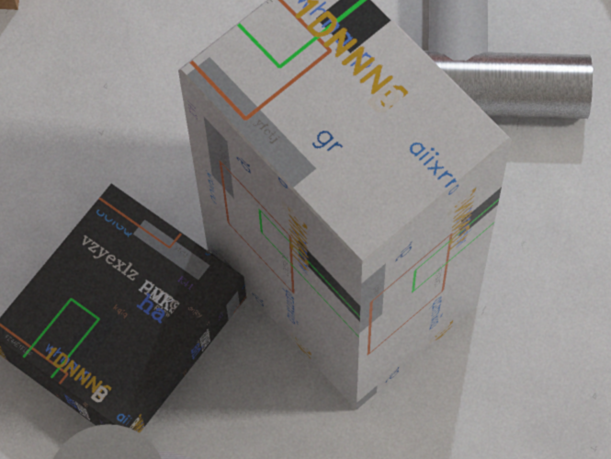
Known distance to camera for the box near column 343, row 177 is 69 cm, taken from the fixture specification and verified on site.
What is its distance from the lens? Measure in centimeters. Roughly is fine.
69 cm.
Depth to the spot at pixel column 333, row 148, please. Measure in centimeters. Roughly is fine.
69 cm.
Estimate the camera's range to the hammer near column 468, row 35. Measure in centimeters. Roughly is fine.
88 cm.
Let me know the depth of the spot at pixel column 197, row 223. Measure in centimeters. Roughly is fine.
87 cm.
